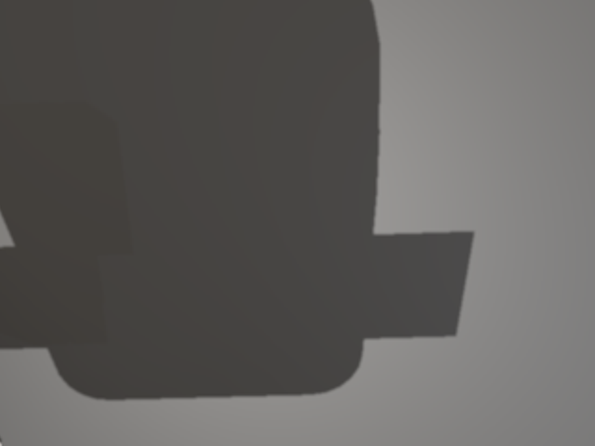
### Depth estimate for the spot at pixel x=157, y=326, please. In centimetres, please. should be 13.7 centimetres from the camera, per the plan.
about 12.4 centimetres

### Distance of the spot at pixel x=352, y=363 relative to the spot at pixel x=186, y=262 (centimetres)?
about 4.5 centimetres

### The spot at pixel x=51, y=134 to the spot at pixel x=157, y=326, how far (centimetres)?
about 4.7 centimetres

